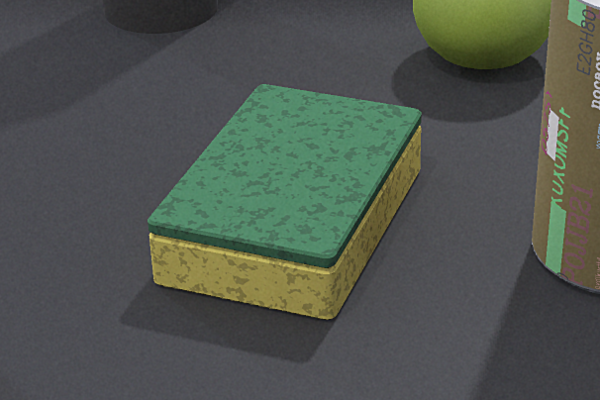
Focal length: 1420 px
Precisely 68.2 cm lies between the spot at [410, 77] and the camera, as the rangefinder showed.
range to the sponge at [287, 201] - 53.7 cm
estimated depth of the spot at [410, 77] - 68.2 cm
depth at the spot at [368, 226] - 54.4 cm
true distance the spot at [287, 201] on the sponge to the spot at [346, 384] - 8 cm
